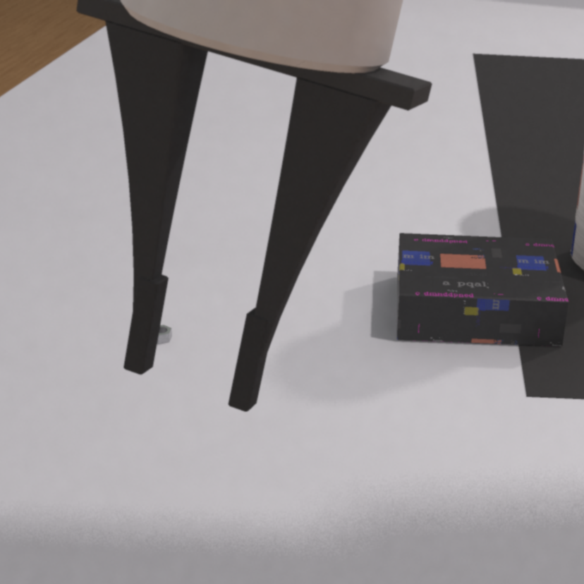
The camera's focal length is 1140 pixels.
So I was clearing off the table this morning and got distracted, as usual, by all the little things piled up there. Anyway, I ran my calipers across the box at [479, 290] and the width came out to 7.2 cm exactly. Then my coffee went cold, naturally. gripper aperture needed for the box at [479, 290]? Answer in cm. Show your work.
Actual size ≈ 7.2 cm (given)
So the width is 7.2 cm.
